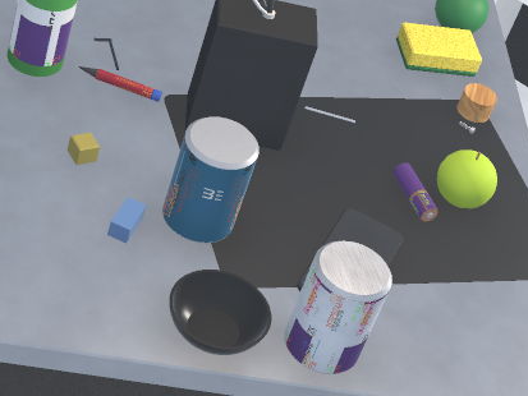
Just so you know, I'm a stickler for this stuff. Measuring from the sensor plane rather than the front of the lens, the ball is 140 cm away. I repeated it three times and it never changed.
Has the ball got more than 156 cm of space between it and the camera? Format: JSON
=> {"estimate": false}
